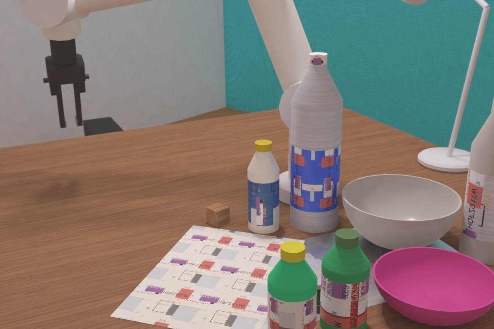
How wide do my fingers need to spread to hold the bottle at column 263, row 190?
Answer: ~5.5 cm
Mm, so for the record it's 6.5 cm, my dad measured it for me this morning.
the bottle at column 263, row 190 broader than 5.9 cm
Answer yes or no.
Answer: yes
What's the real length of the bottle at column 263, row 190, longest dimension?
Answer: ~20.1 cm
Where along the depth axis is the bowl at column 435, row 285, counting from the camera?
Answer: ~105.2 cm
